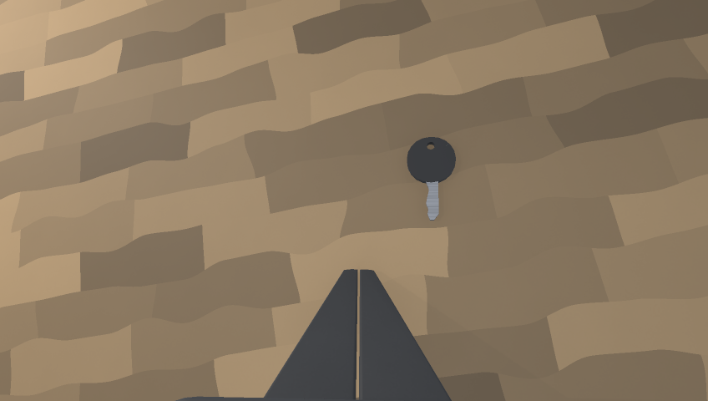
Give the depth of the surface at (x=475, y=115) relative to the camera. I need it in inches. 6.8 inches
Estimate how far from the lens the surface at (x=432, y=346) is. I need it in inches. 6 inches
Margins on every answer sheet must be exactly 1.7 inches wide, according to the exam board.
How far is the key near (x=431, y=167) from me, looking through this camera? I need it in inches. 6.6 inches
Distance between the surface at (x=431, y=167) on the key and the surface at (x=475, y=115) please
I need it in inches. 1.4 inches
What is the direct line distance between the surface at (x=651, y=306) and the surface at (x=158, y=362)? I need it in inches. 9 inches
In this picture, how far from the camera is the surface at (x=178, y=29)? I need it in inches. 8.8 inches
